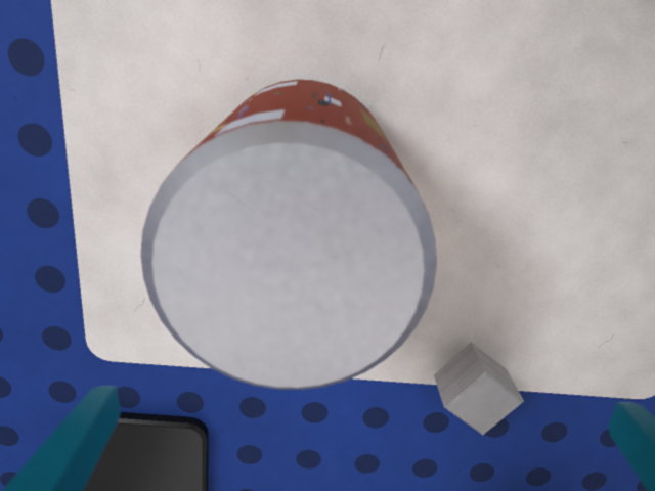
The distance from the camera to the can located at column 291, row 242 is 0.12 metres.
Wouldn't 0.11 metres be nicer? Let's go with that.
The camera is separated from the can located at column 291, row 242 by 0.12 metres.
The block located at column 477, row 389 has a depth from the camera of 0.24 metres.
